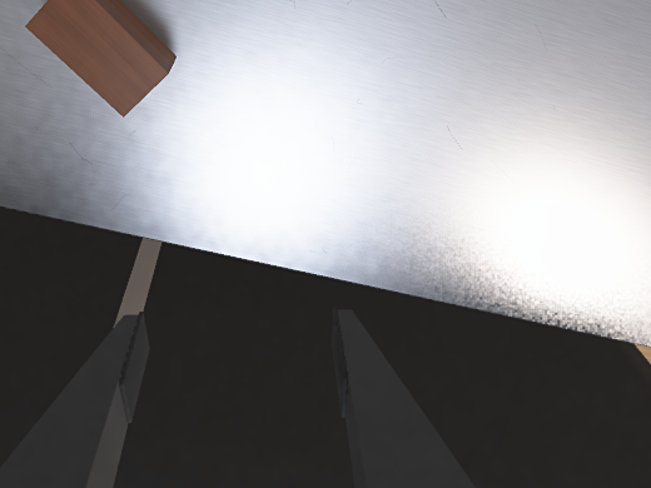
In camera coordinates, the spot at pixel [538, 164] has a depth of 35 cm.
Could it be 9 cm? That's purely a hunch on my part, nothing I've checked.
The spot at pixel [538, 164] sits 35 cm from the camera.
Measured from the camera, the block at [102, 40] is 26 cm away.
